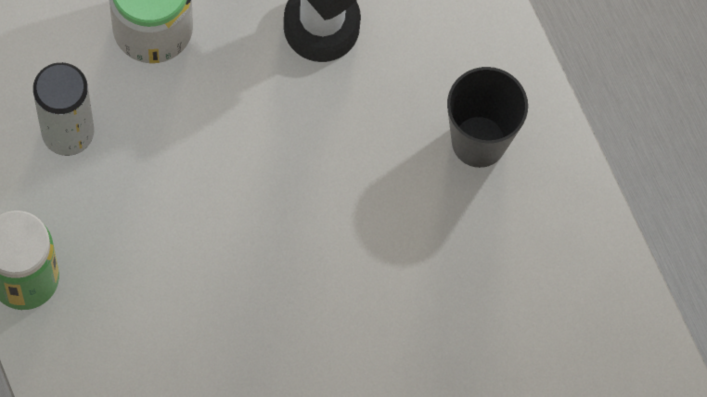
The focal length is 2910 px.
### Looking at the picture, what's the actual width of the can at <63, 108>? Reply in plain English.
The physical width of the can at <63, 108> comes out to 0.05 meters.

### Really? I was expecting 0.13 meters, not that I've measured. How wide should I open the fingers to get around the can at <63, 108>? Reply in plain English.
Measured across, the can at <63, 108> comes to 0.05 meters.

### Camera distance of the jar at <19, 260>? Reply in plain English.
The range from the camera to the jar at <19, 260> is 2.75 meters.

